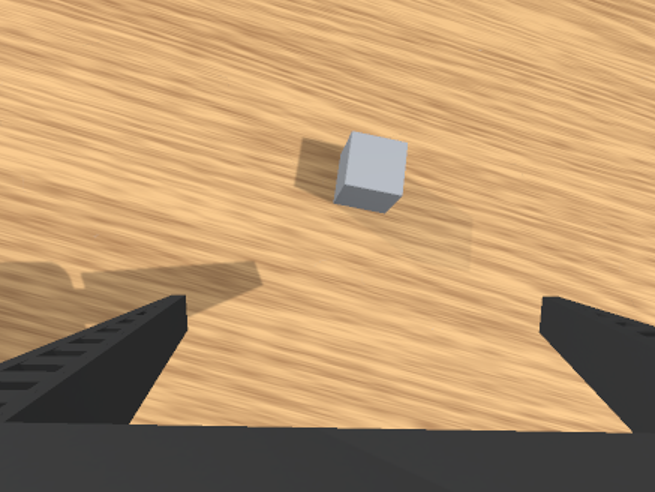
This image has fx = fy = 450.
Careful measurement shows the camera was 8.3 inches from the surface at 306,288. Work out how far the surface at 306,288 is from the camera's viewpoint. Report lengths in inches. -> 8.3 inches.
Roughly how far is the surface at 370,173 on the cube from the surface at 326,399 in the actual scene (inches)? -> 4 inches.
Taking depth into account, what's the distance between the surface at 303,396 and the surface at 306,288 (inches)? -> 1.9 inches.
